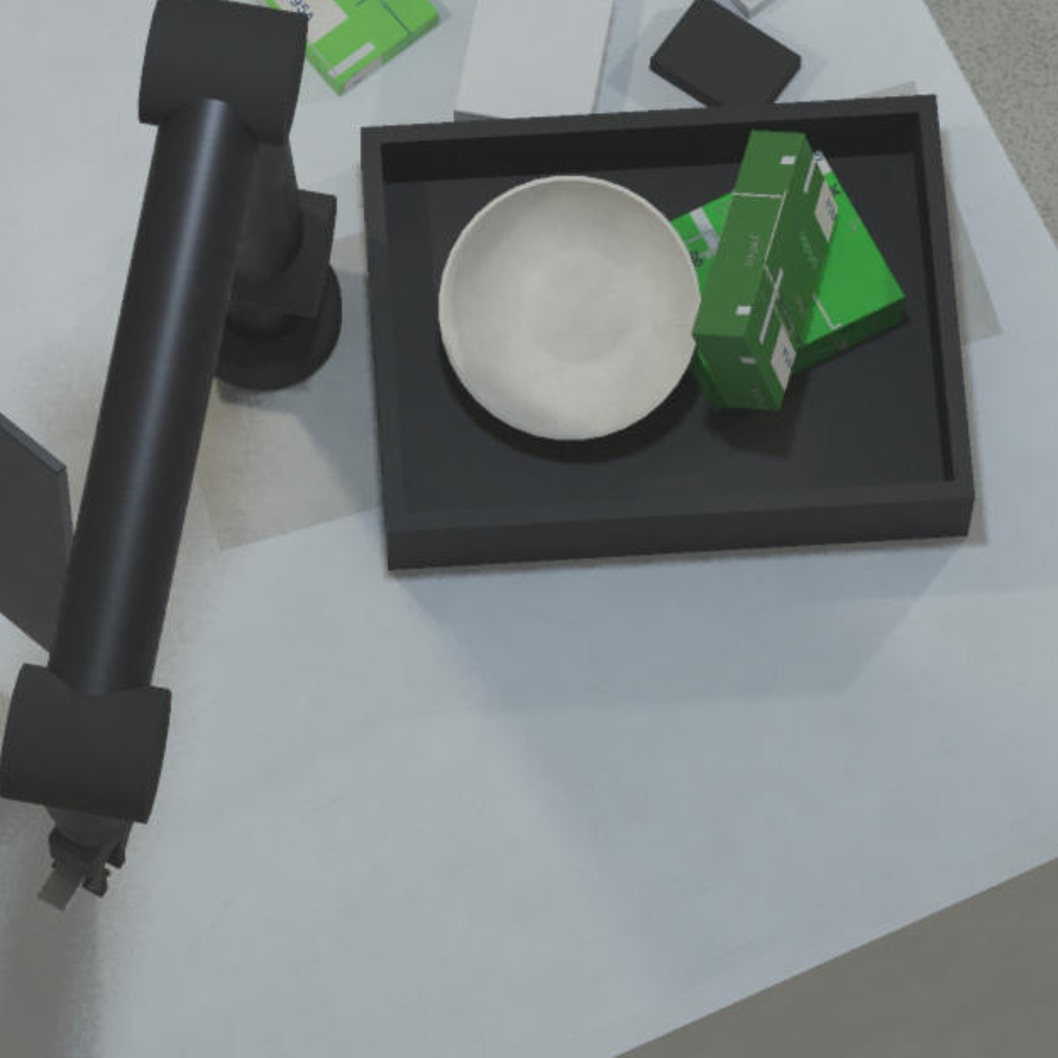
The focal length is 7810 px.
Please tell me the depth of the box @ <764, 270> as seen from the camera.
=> Its depth is about 5.27 m.
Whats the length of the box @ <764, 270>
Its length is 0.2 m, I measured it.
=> That's given as 0.2 m.
